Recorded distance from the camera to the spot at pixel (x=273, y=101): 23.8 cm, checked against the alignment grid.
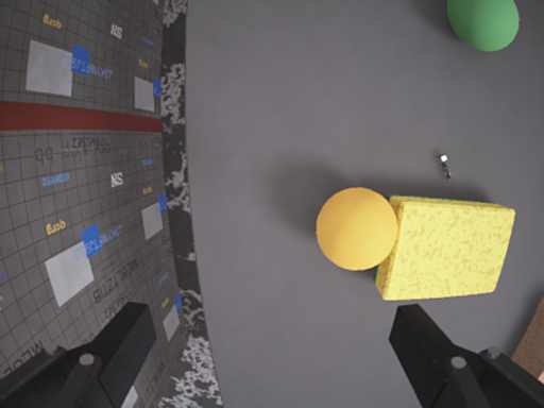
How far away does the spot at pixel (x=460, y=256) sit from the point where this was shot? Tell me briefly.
22 cm from the camera.
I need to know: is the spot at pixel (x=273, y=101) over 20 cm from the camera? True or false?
true
